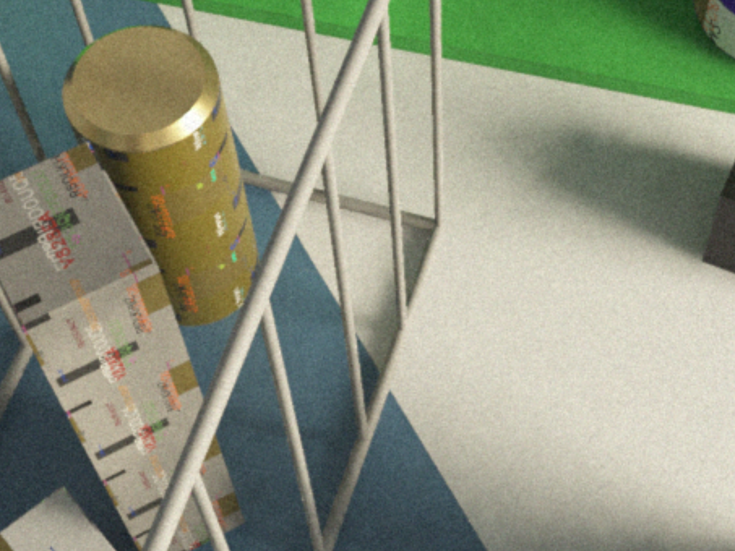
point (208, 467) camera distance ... 21 in
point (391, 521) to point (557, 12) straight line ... 10 in
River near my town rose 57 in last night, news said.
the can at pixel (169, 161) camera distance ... 21 in
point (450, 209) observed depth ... 26 in
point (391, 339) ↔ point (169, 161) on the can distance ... 6 in
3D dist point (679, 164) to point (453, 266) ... 4 in
